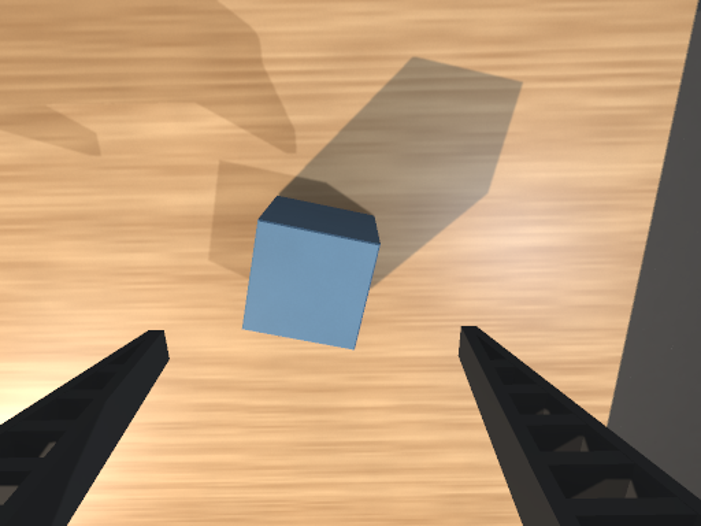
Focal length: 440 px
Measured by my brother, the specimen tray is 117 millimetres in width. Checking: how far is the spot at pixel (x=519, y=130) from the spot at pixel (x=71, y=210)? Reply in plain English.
The distance from the spot at pixel (x=519, y=130) to the spot at pixel (x=71, y=210) is 215 millimetres.
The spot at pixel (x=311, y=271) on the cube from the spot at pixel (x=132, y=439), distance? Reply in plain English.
As the crow flies, the spot at pixel (x=311, y=271) on the cube to the spot at pixel (x=132, y=439) is 173 millimetres.
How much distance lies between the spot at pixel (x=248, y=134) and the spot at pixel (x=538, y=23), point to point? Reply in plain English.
The segment joining the spot at pixel (x=248, y=134) and the spot at pixel (x=538, y=23) has a length of 134 millimetres.
